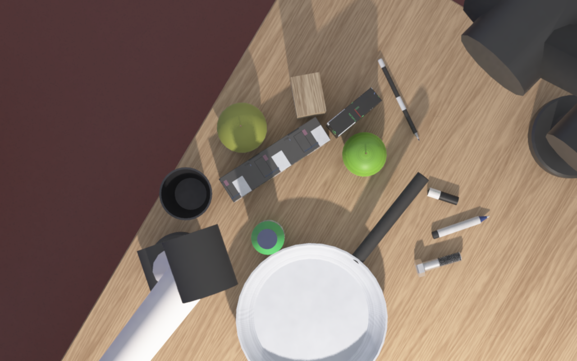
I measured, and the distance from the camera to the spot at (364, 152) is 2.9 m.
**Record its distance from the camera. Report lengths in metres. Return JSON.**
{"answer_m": 2.9}

